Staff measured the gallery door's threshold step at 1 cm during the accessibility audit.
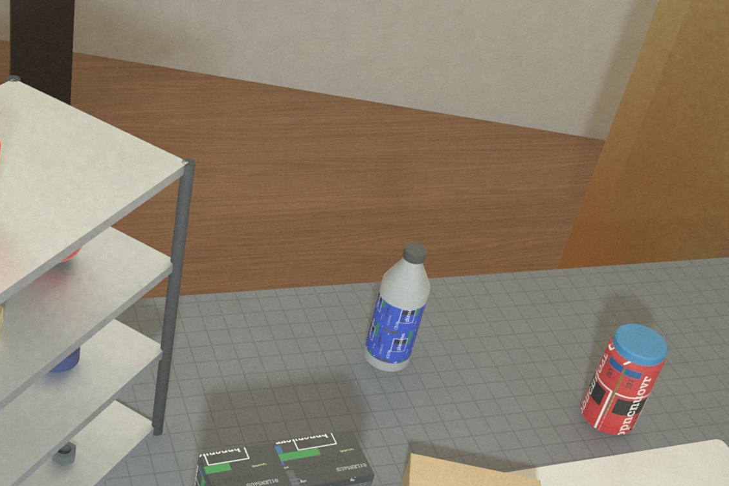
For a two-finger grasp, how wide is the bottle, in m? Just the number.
0.06
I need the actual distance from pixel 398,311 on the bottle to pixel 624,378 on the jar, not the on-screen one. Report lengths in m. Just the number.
0.3
